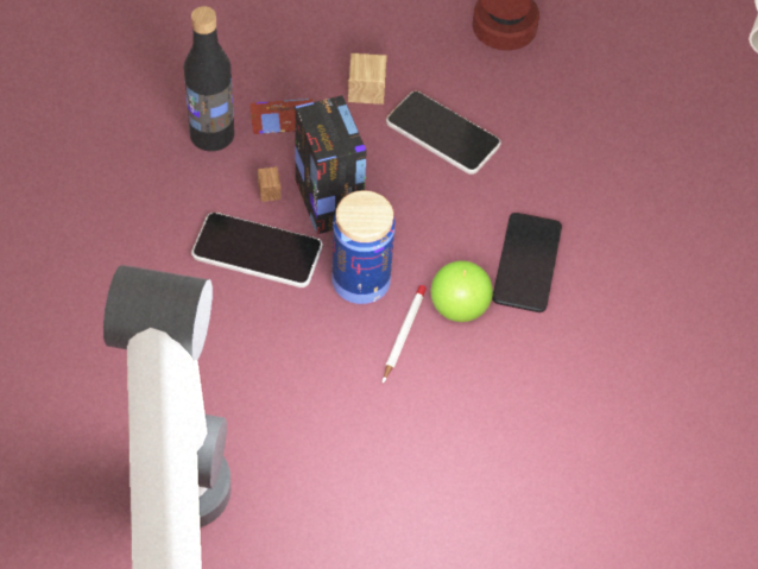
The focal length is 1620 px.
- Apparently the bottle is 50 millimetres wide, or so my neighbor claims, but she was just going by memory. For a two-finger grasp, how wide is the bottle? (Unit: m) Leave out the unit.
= 0.06
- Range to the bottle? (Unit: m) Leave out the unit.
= 2.05
